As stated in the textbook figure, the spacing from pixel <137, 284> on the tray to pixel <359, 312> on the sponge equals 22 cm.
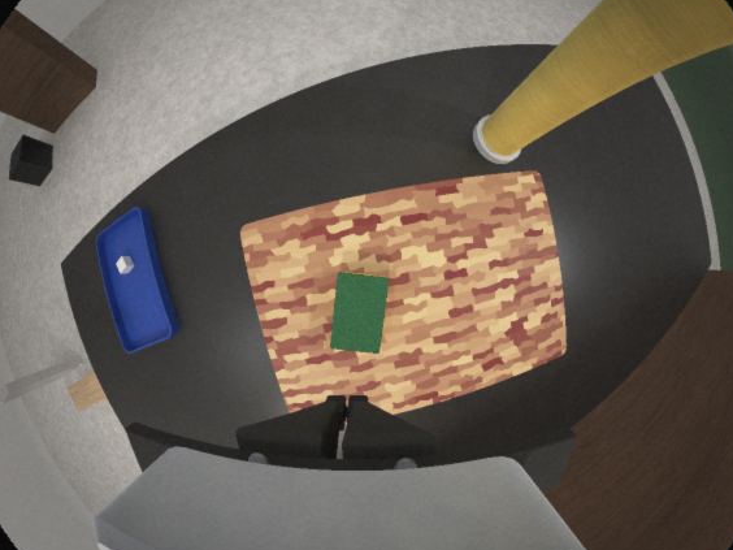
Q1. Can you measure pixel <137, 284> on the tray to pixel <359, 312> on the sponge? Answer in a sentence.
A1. I get 22 cm.

